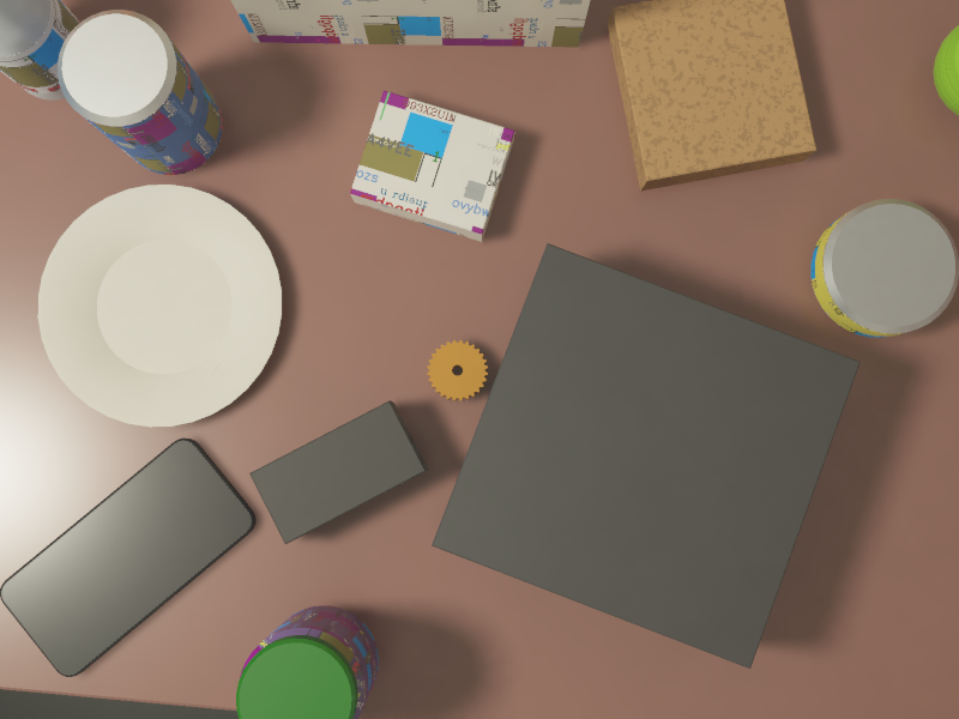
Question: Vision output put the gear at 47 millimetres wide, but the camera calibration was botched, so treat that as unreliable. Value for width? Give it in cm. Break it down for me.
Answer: Depth ~ 72.0 cm
Edges: (430, 370), (484, 370)
Span in pixels = 484 - 430 = 54 px
Focal length ~ 1140 px
Real span = depth * span in pixels / focal length = 72.0 * 54 / 1140 = 3.4 cm
